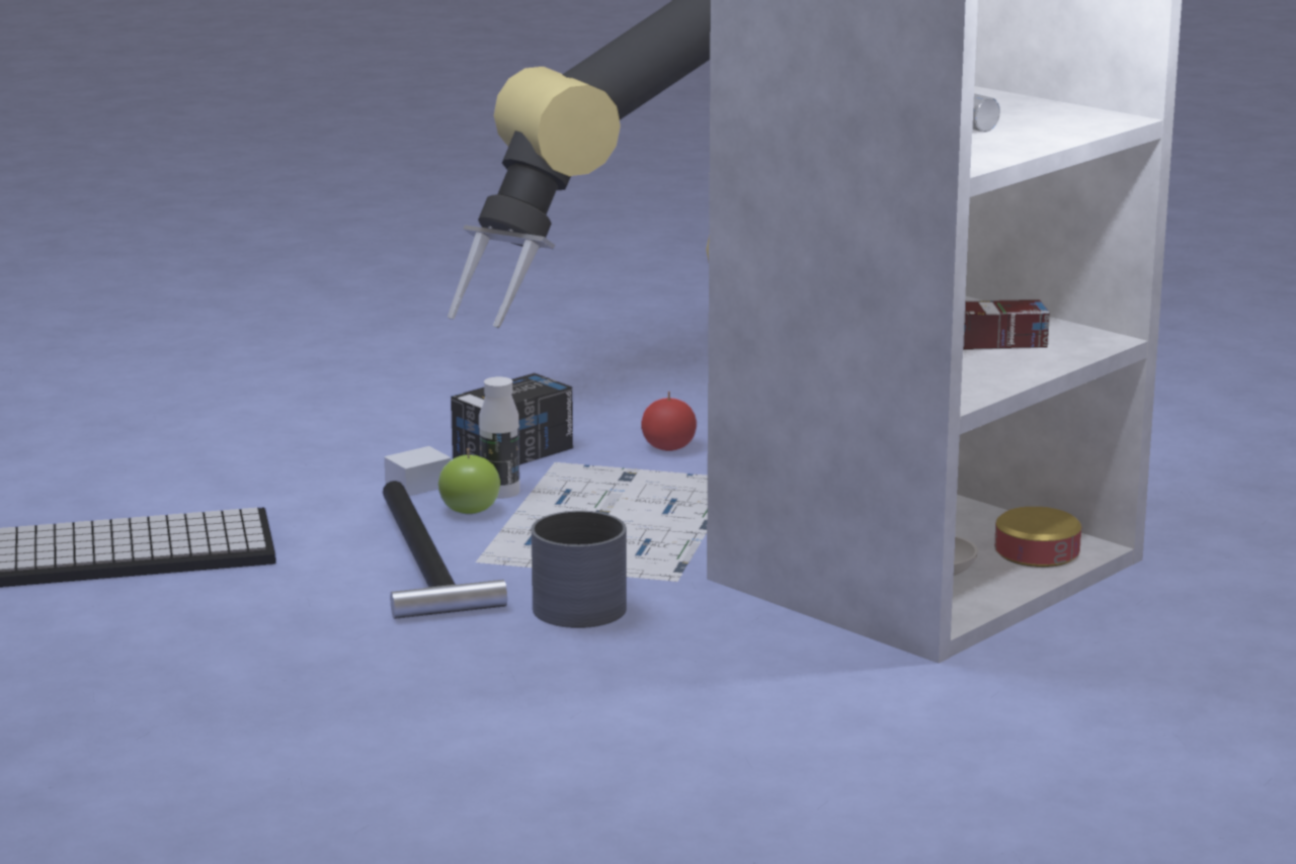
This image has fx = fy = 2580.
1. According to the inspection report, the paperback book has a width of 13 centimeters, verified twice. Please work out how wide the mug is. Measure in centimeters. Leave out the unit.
9
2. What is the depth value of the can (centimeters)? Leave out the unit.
254
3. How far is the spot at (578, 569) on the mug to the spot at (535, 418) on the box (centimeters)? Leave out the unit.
46
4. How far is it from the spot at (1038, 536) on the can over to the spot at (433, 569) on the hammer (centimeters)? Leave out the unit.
59
